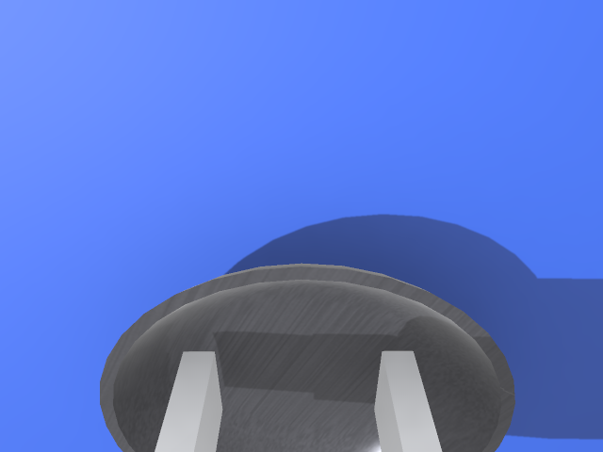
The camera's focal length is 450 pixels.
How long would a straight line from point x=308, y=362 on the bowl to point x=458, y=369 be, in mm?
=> 38 mm.
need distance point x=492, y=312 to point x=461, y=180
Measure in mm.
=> 40 mm.
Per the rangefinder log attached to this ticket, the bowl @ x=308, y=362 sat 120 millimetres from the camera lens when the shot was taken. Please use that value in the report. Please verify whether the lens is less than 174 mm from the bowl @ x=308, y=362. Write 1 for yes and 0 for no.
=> 1
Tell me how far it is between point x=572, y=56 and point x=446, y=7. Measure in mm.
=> 25 mm.
